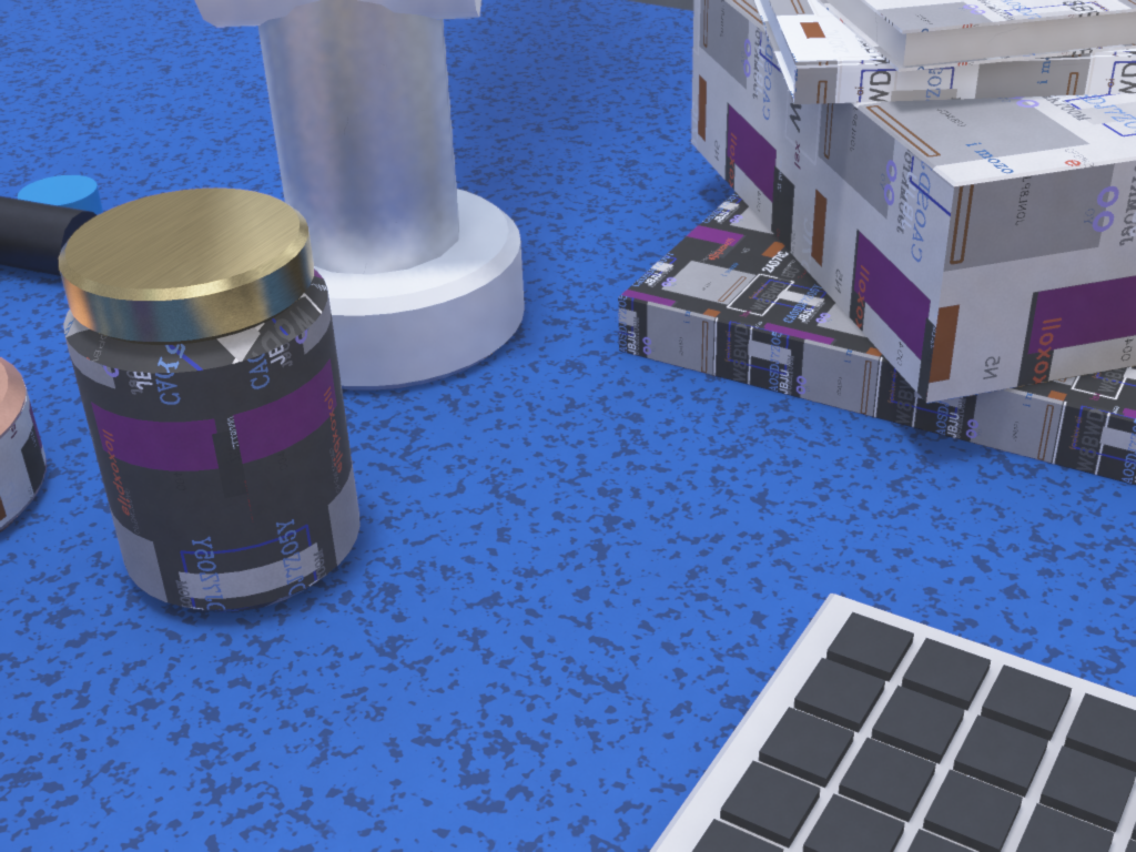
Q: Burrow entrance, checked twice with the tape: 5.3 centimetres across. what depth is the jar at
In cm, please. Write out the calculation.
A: True size ~ 11.2 cm
Edges: (179, 191), (239, 611)
Apparent size = sqrt((239 - 179)**2 + (611 - 191)**2) = 424 px
Focal length ~ 1420 px
Depth = focal length * true size / apparent size = 1420 * 11.2 / 424 = 37.5 cm
